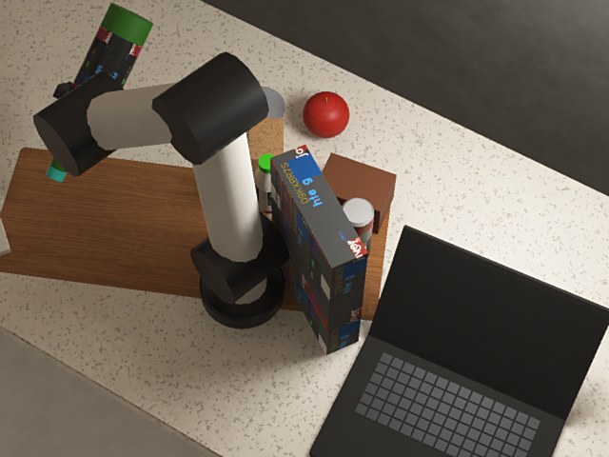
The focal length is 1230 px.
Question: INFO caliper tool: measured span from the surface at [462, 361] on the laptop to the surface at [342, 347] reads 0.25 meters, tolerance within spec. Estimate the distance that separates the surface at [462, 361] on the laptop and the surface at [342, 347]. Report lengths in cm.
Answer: The vector from the surface at [462, 361] on the laptop to the surface at [342, 347] has a length of 25 centimetres.

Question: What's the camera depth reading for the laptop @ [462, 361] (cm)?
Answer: The z-distance from the camera to the laptop @ [462, 361] is 249 centimetres.

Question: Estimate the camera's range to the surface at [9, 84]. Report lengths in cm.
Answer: The camera sees the surface at [9, 84] at a depth of 289 centimetres.

